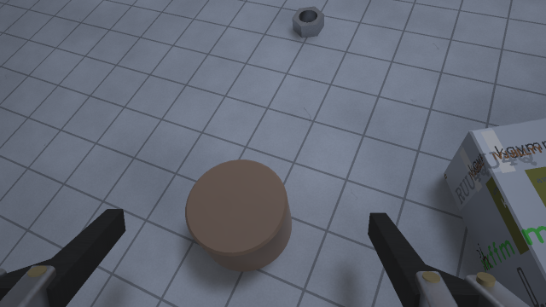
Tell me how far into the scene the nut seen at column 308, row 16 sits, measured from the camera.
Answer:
10.2 inches
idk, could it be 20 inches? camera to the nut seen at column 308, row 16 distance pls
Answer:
10.2 inches
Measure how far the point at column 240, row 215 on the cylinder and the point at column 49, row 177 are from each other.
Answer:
5.3 inches
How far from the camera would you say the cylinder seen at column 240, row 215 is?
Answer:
6.3 inches
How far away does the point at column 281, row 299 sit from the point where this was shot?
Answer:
6.5 inches
